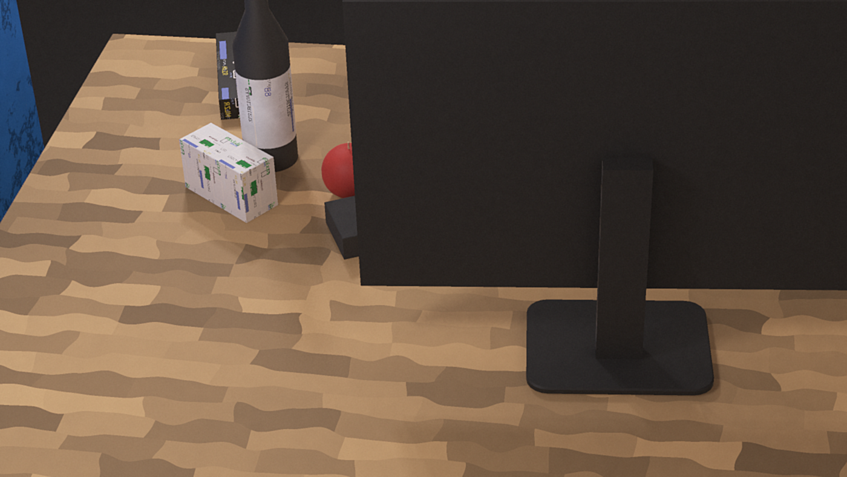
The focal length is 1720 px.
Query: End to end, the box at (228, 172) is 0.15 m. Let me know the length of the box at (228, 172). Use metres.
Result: I'll go with the given 0.15 m.
